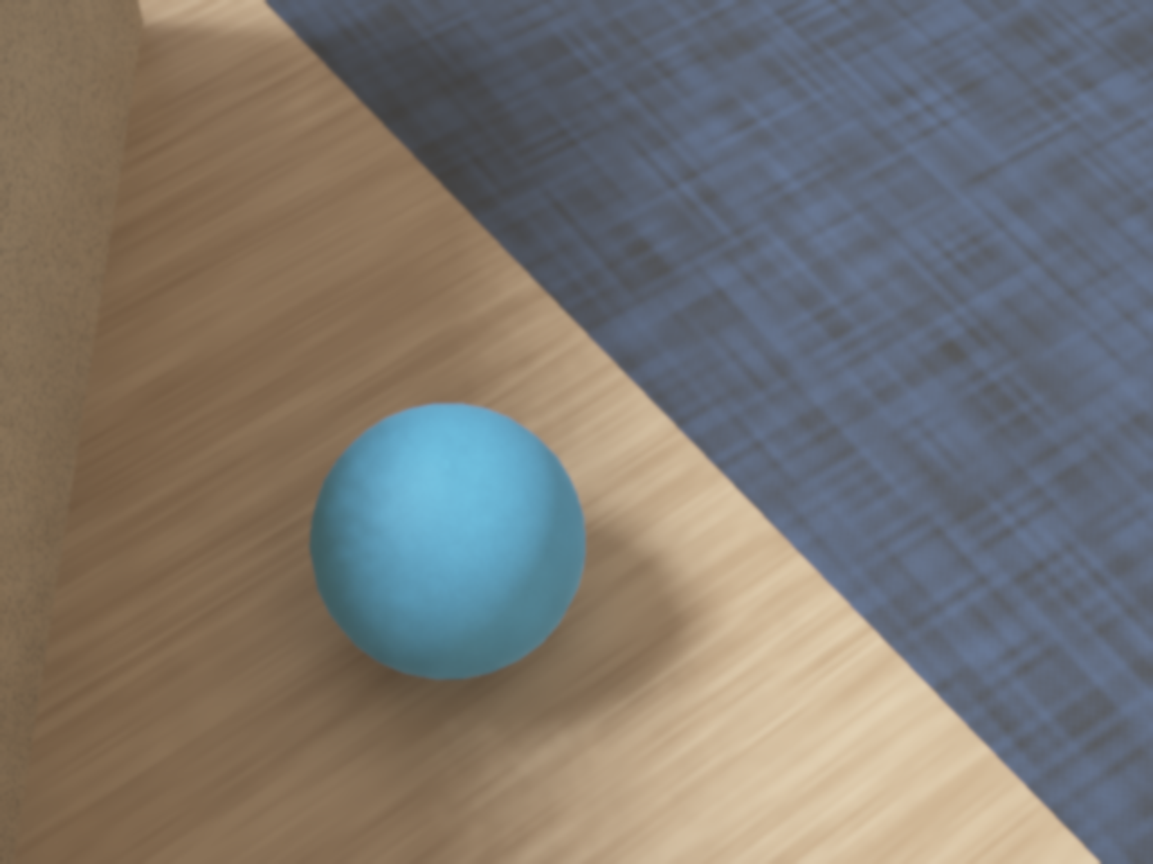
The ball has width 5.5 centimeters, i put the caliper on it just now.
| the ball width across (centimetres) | 5.5 |
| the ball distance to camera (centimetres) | 37.9 |
